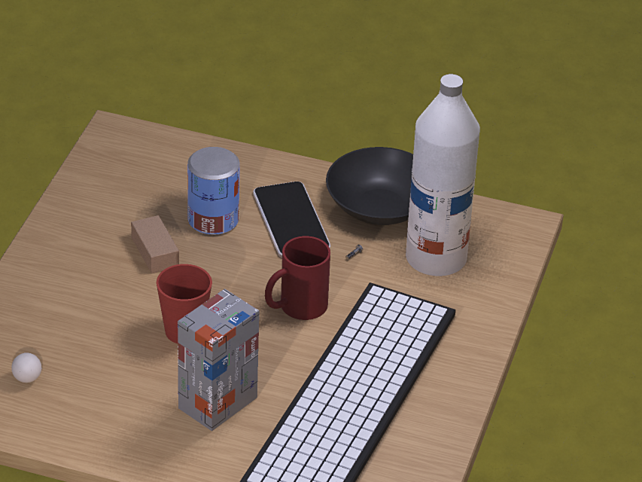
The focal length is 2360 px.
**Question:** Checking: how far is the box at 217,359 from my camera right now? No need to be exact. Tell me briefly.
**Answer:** The range from the camera to the box at 217,359 is 3 m.

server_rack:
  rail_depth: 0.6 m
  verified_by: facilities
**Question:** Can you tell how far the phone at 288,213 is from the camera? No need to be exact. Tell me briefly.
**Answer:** Measured from the camera, the phone at 288,213 is 3.4 m away.

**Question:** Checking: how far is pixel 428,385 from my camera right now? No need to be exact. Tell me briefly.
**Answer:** Pixel 428,385 is at a depth of 3.2 m.

